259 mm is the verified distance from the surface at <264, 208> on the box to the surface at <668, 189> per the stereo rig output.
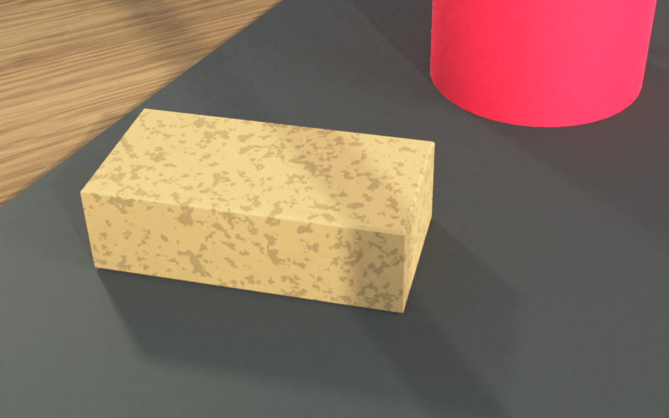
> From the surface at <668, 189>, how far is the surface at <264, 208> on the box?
259 mm
